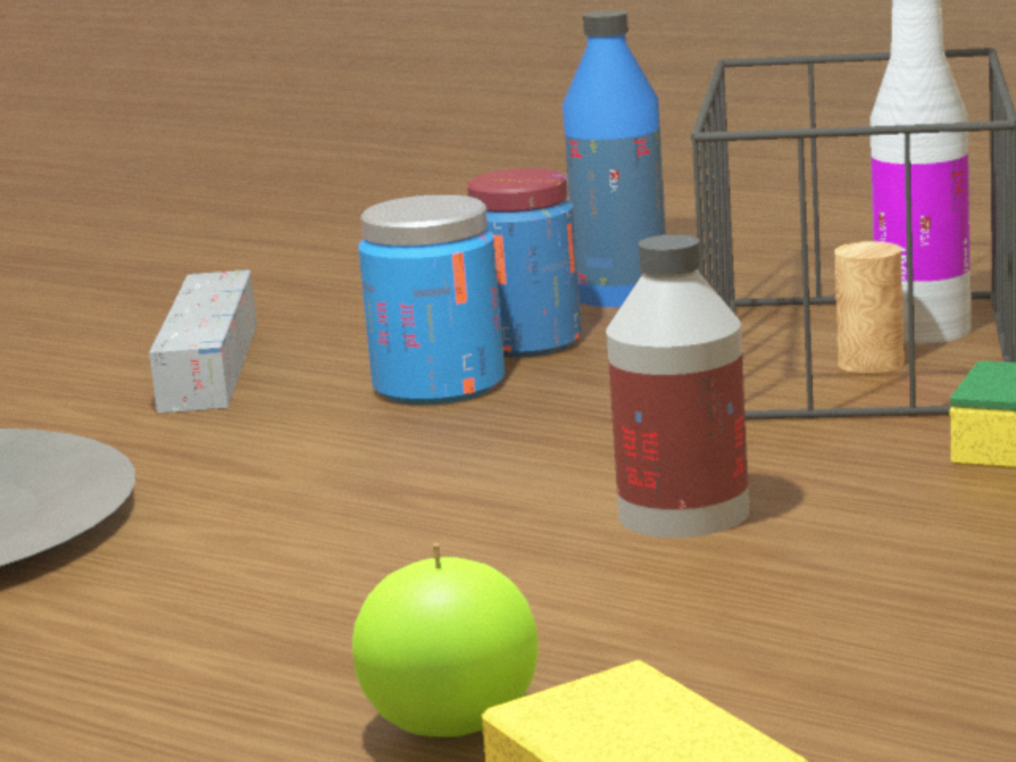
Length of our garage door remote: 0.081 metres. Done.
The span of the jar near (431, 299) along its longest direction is 0.13 metres.
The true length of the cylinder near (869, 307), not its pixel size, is 0.08 metres.
